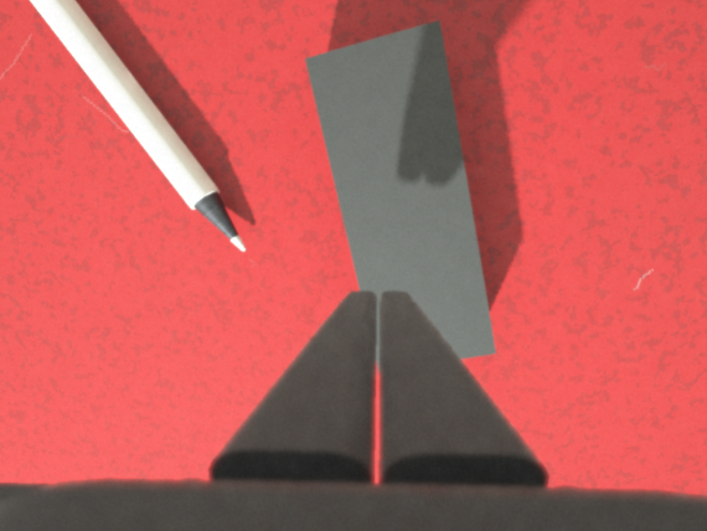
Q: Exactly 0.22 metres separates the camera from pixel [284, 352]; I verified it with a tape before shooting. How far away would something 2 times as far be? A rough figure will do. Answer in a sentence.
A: Going by the figure you gave, it's 0.44 metres.
